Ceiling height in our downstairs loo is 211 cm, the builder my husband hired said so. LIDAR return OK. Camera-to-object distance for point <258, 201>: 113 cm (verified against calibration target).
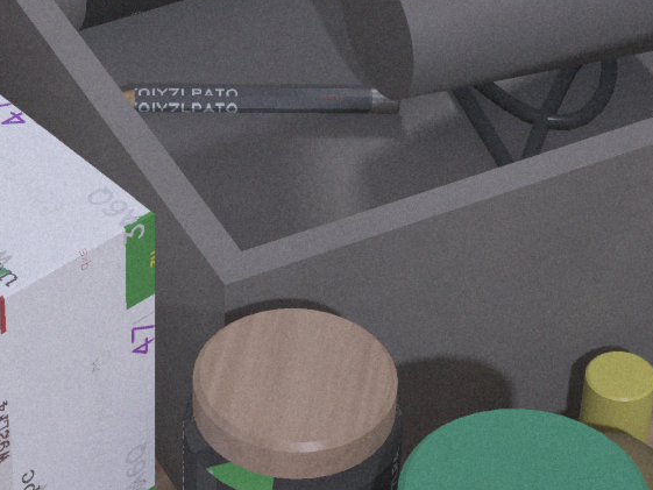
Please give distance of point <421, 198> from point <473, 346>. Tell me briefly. I get 7 cm.
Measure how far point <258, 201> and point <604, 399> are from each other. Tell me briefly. Straight line: 18 cm.
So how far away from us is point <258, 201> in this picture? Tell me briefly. Depth: 113 cm.
